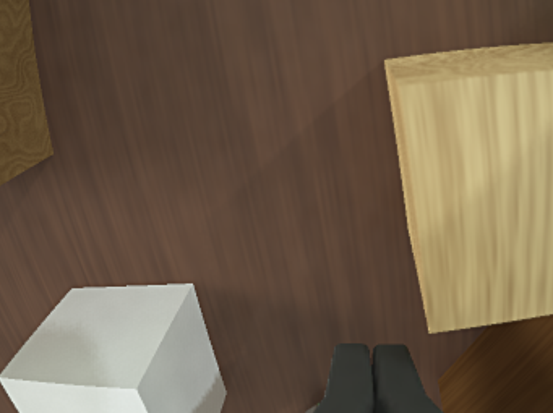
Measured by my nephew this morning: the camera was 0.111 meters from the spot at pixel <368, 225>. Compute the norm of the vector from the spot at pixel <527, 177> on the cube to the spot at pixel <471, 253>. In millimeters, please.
14 millimeters.
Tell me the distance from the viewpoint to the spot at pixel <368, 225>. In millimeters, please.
111 millimeters.
